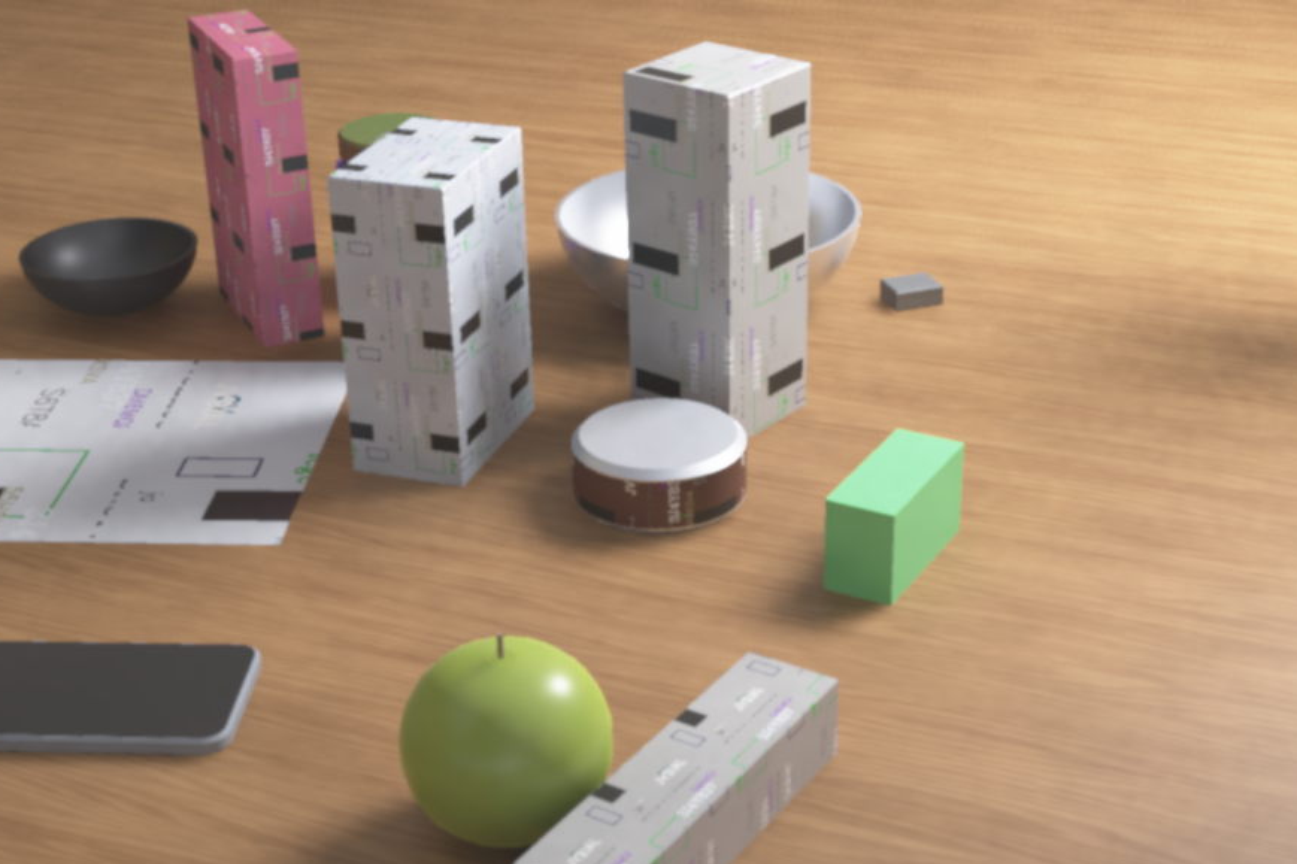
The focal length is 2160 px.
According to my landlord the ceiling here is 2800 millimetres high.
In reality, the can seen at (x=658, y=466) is 83 millimetres wide.
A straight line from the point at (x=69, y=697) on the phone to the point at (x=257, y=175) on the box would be 390 millimetres long.
